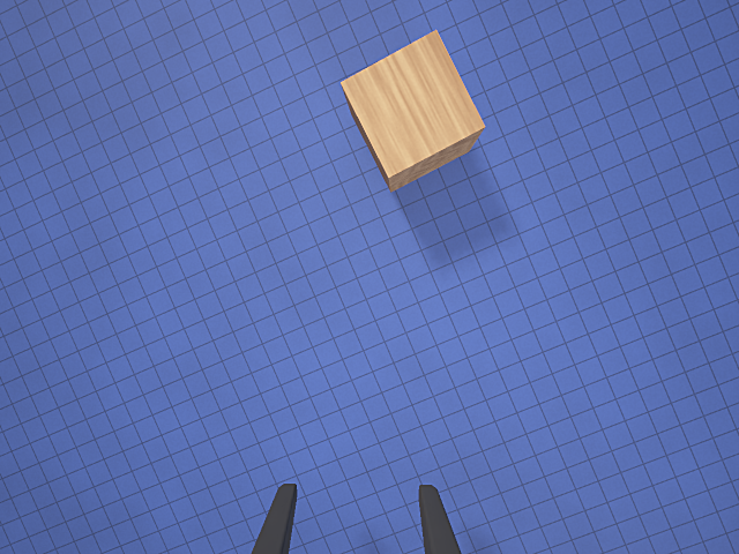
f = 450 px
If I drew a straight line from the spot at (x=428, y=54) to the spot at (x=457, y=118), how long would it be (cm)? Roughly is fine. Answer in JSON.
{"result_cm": 2}

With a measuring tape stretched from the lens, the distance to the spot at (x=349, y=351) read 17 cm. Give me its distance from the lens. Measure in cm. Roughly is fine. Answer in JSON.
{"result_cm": 17}

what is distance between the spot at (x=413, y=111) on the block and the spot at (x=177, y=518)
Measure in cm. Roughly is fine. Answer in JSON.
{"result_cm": 18}

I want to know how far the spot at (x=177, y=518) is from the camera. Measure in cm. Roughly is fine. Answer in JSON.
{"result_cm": 18}

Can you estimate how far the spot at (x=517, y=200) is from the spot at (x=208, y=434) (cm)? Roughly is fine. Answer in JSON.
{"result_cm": 15}

